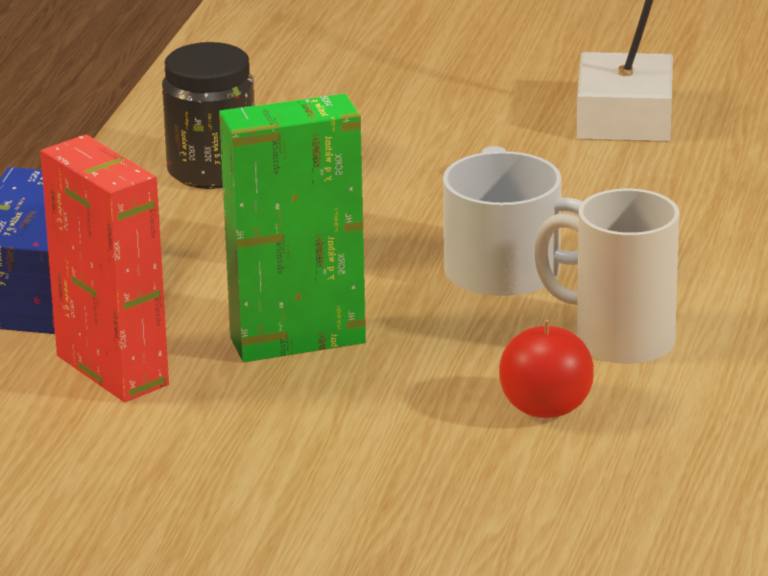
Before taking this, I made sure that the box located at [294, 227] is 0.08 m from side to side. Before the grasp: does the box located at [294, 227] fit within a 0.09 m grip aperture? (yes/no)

Yes.

